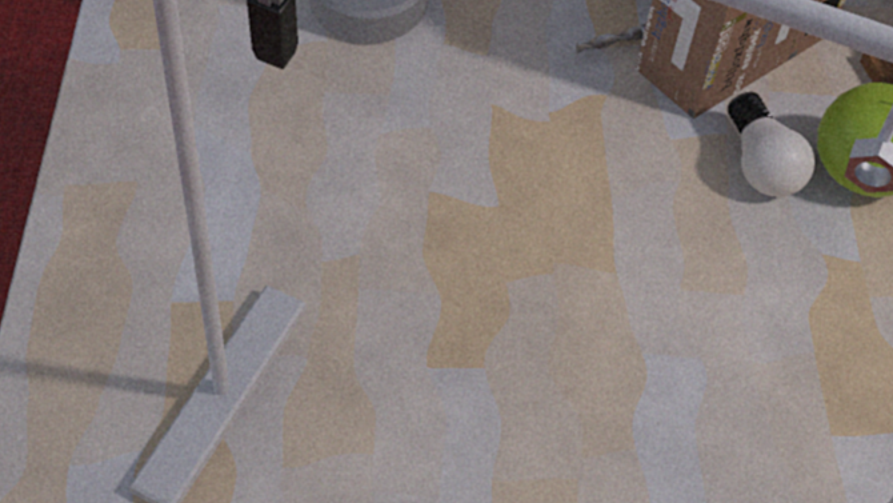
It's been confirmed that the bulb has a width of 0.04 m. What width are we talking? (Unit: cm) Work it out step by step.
Physical size = 4.0 cm (given)
No estimate is needed, so the answer is 4.0 cm.
